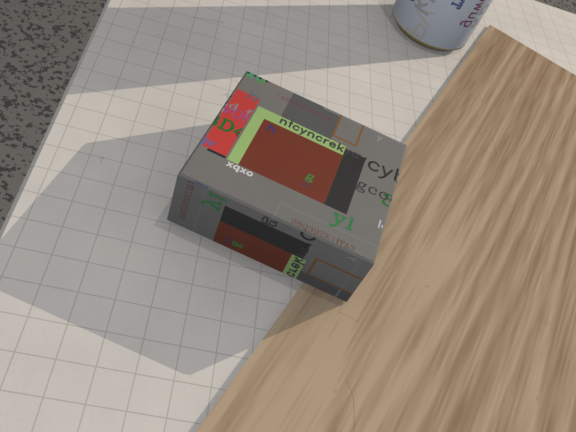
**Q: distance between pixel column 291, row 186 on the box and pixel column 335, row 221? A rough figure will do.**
The distance is about 2 cm.

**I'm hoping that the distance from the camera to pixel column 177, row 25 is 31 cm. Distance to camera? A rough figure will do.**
32 cm.

